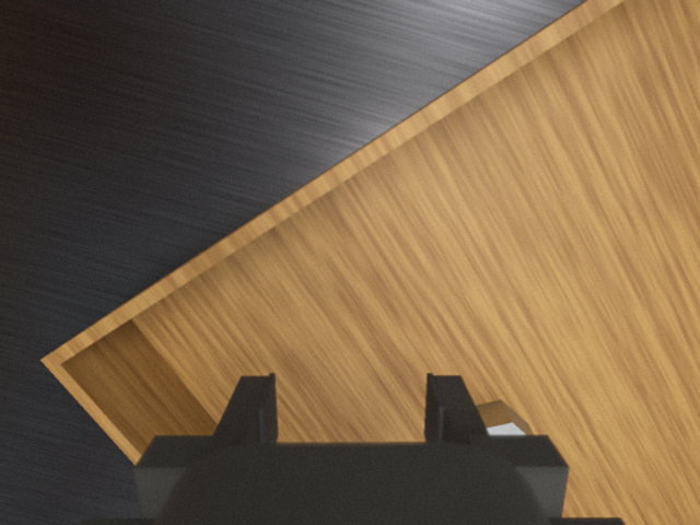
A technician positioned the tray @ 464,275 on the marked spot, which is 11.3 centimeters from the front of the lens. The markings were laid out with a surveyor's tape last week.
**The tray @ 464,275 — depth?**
11.3 centimeters.

